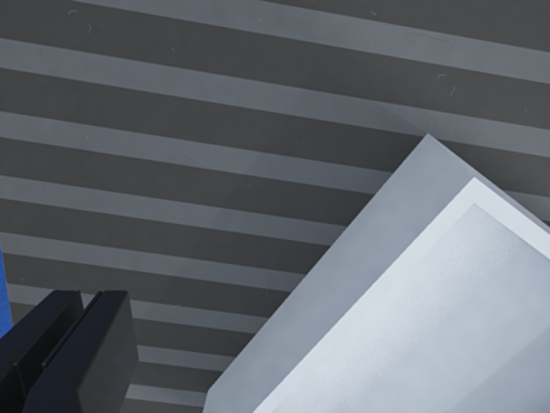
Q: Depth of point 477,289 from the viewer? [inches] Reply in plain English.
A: Close to 9.4in.
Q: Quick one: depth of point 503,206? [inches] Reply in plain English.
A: I'd say 6in.
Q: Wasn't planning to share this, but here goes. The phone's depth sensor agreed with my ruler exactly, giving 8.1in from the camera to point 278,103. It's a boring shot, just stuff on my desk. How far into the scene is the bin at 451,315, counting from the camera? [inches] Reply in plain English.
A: The camera is 9.7in from the bin at 451,315.
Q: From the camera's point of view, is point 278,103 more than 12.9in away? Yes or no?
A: no
